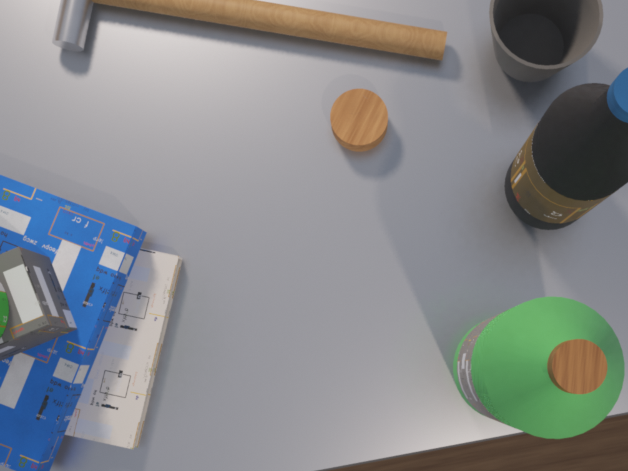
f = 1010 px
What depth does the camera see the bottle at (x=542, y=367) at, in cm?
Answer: Looks like 57.2 cm.
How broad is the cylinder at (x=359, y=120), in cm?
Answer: I'd say 4.8 cm.
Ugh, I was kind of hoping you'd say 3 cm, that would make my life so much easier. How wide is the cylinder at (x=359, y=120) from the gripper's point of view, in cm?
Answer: It's about 4.8 cm across.
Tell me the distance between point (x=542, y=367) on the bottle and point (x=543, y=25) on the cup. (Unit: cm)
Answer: Straight line: 41.4 cm.
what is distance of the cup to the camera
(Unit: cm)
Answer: Maybe 88.4 cm.
